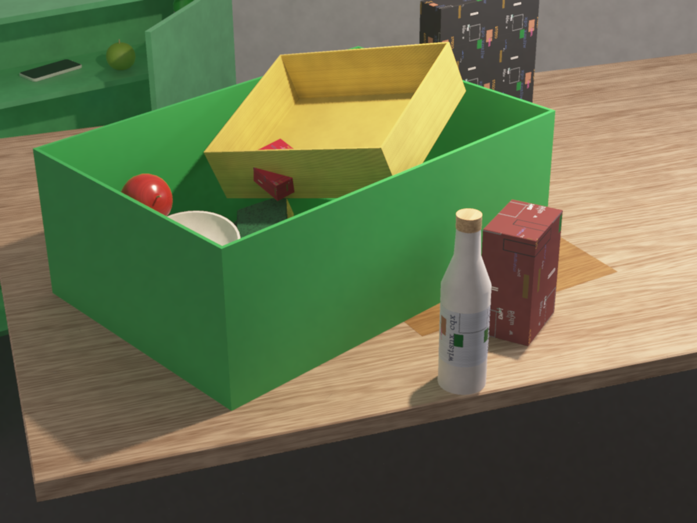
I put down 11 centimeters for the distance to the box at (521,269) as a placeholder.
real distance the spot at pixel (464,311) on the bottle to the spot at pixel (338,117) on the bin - 48 centimeters
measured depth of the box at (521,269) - 156 centimeters
